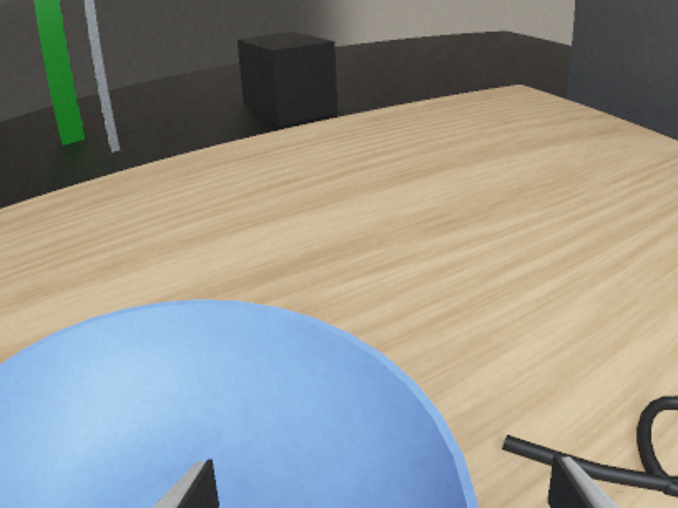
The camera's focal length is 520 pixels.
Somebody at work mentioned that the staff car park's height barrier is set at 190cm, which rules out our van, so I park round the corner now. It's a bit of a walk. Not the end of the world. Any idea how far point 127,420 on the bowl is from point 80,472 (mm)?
29 mm.
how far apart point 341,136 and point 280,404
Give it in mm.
330 mm.
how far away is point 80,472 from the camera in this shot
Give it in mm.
171 mm.
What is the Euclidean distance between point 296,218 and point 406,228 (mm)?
73 mm.
